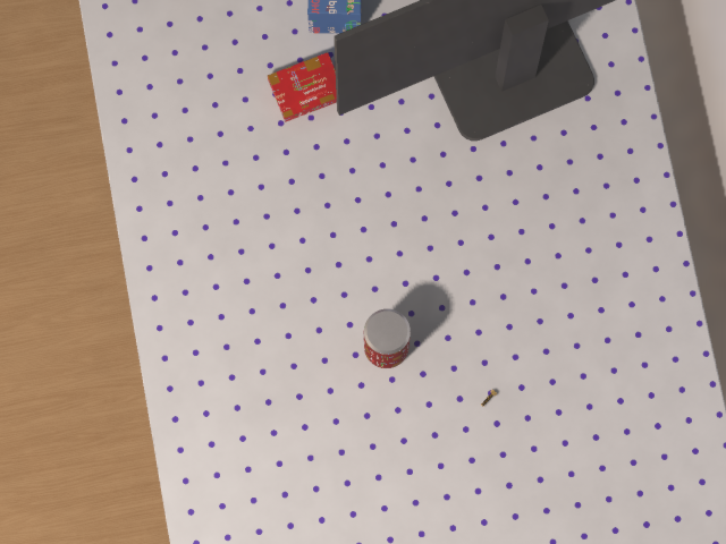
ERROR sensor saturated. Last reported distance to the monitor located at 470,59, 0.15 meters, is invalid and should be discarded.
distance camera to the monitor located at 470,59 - 3.45 meters.
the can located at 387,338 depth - 3.39 meters.
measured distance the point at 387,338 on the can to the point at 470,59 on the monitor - 0.42 meters.
